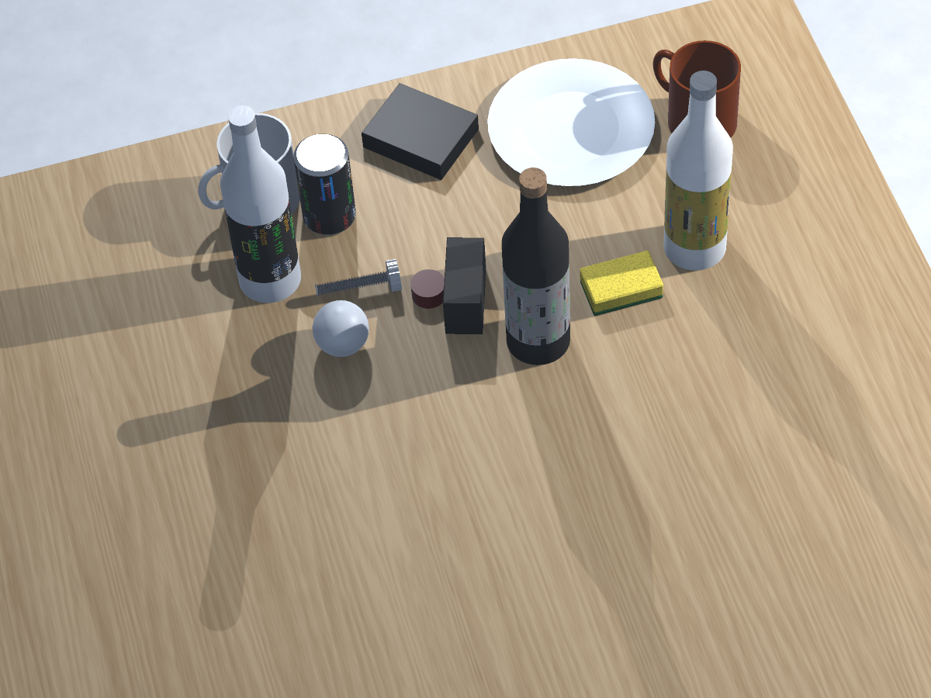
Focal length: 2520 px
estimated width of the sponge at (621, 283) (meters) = 0.06
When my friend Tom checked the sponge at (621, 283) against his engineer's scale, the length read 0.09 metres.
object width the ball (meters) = 0.06
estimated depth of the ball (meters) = 2.88
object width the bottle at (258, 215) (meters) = 0.07
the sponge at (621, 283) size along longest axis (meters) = 0.09
